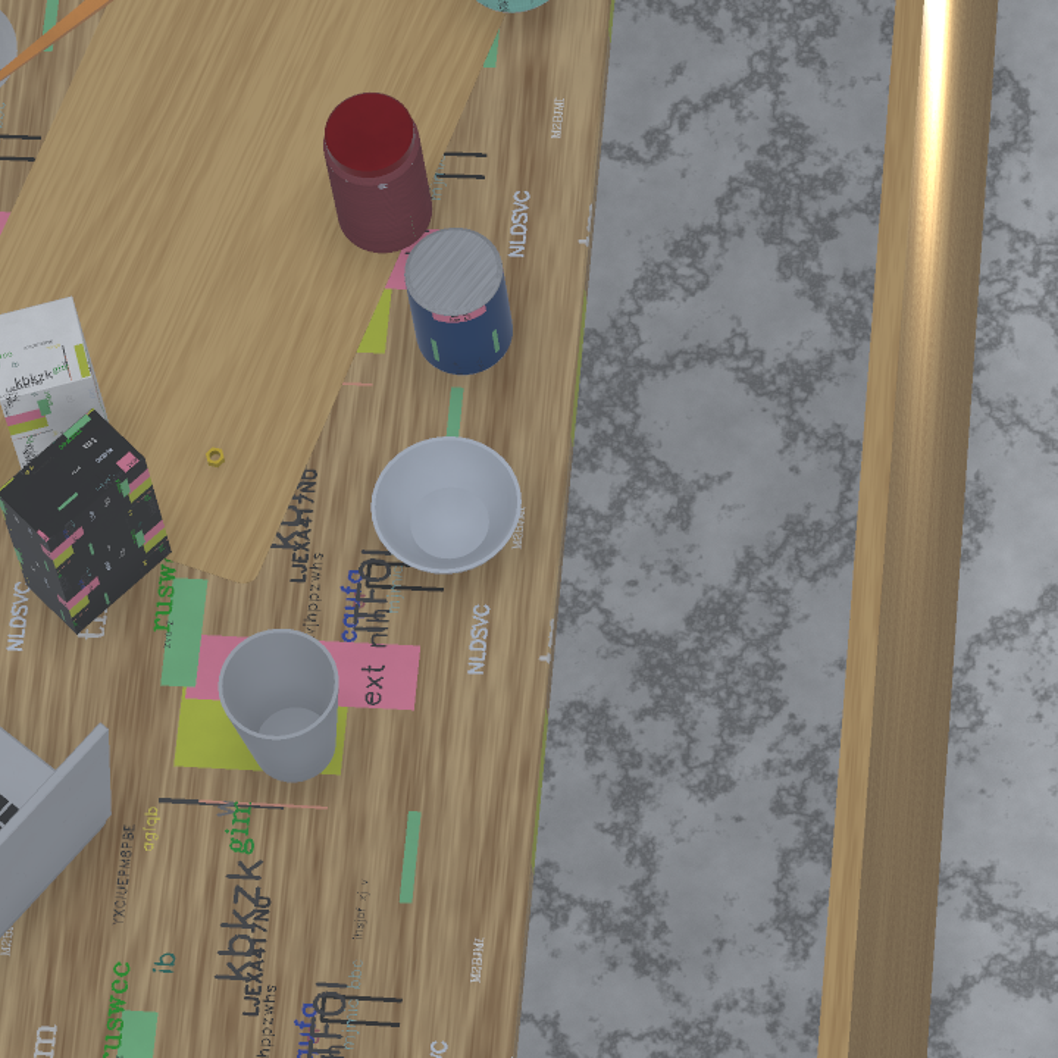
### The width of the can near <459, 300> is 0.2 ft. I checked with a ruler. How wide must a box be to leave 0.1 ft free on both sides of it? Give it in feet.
0.4

